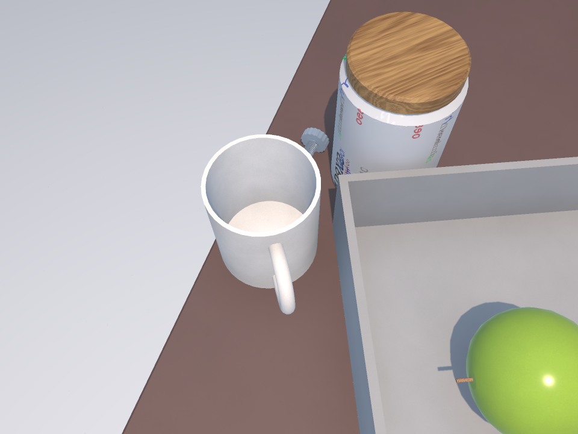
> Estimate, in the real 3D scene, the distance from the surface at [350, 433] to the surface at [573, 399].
Approx. 14.1 cm.
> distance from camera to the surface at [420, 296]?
Approx. 39.3 cm.
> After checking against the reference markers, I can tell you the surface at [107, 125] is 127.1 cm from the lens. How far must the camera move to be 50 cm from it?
77.1 cm.
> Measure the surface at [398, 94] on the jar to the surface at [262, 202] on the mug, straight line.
Approx. 16.3 cm.
